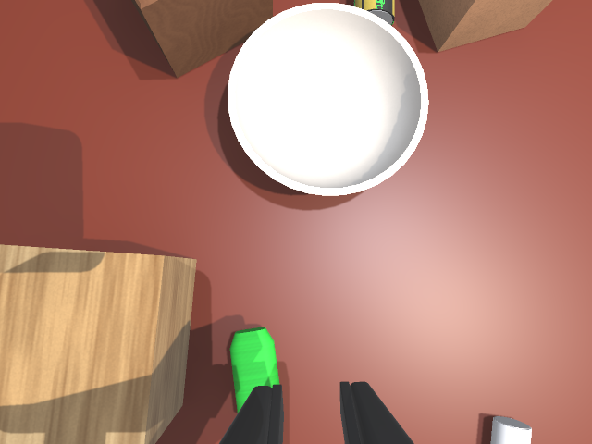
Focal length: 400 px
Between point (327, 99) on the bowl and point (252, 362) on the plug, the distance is 0.119 metres.
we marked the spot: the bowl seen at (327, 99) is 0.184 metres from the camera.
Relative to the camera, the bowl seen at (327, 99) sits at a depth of 0.184 metres.
